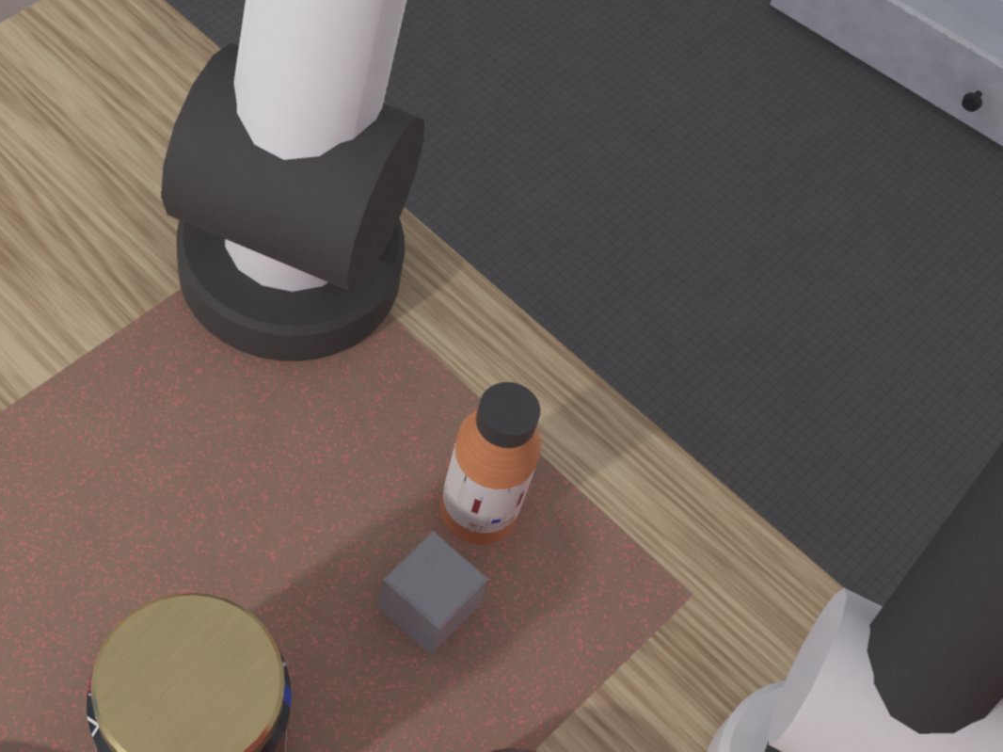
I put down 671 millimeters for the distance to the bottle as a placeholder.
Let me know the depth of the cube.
About 738 millimeters from the camera.
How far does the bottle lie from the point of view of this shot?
Around 726 millimeters.
